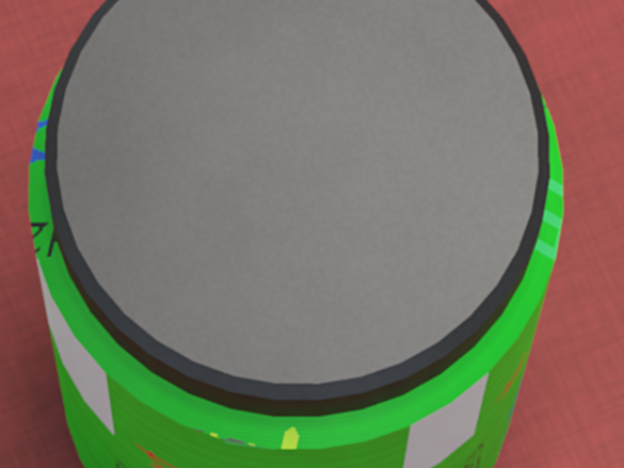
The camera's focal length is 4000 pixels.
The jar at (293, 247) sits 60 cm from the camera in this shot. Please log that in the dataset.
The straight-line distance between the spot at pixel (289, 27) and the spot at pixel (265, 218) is 3 cm.
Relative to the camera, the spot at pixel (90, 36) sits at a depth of 61 cm.
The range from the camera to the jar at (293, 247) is 60 cm.
